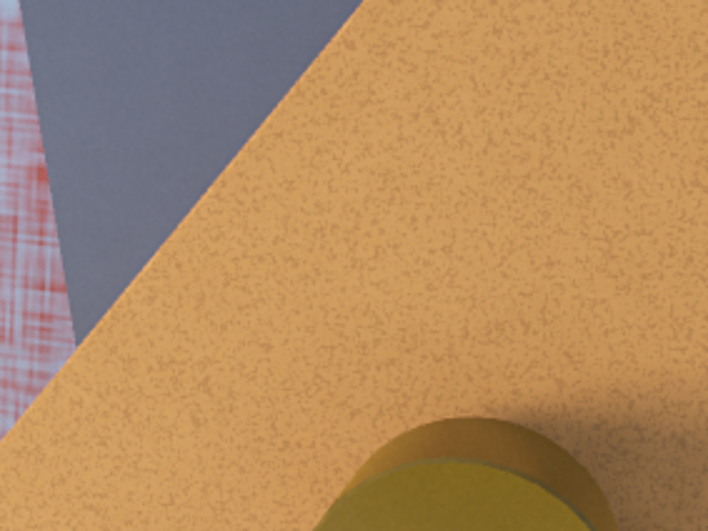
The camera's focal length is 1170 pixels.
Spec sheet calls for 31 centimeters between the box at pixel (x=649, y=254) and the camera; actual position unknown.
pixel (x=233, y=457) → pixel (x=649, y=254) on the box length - 7.9 centimeters
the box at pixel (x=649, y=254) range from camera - 18.8 centimeters
